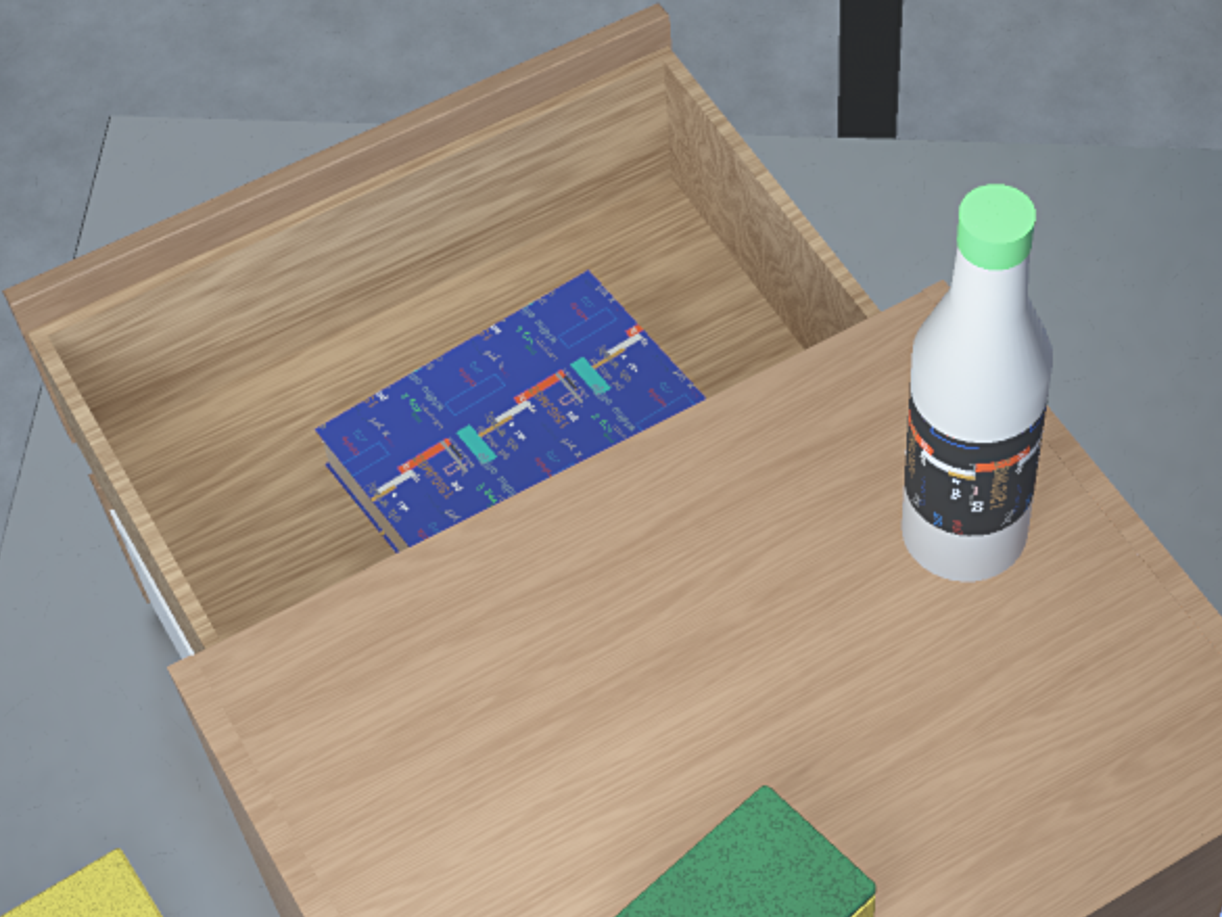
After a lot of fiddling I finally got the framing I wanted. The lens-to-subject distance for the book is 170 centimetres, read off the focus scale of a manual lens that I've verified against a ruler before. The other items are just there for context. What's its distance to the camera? 170 centimetres
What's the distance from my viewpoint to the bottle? 131.8 centimetres
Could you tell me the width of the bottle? 7.4 centimetres
